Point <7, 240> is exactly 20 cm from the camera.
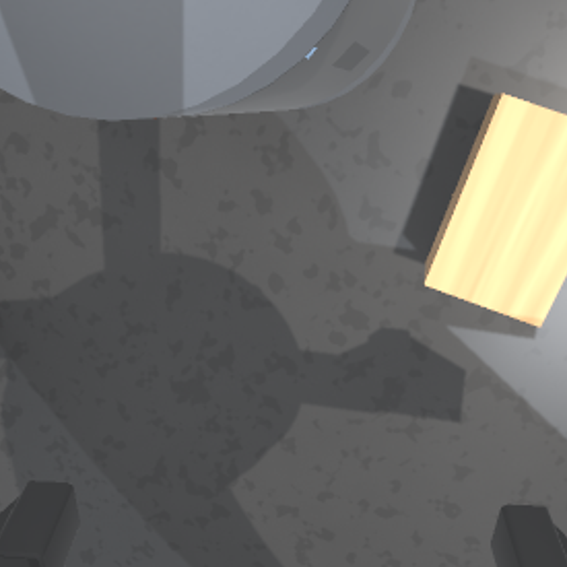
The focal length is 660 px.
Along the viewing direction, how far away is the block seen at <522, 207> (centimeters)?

14.1

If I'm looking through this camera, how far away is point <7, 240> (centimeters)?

20

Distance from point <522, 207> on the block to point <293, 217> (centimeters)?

6.1

